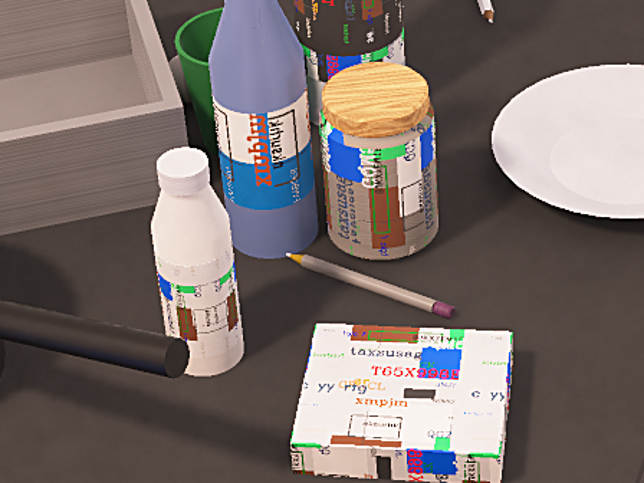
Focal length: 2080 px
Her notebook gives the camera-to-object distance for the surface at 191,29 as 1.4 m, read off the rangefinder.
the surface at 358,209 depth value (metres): 1.3
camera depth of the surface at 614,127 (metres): 1.4
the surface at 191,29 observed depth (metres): 1.4
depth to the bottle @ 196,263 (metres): 1.2
